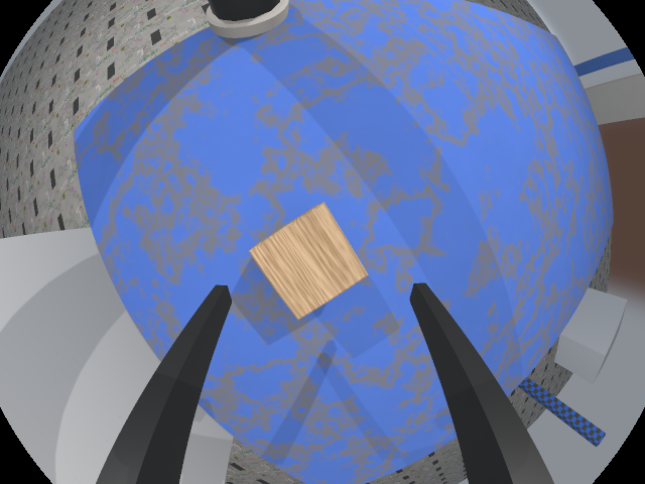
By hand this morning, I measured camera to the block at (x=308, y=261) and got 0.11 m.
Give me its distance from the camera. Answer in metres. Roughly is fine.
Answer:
That's 0.11 m.
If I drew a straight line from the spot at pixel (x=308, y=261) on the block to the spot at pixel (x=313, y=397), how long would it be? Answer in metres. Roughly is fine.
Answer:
I get 0.14 m.
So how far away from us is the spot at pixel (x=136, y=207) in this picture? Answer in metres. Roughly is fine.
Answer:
That's 0.13 m.
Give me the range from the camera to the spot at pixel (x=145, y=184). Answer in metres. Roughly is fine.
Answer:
That's 0.13 m.
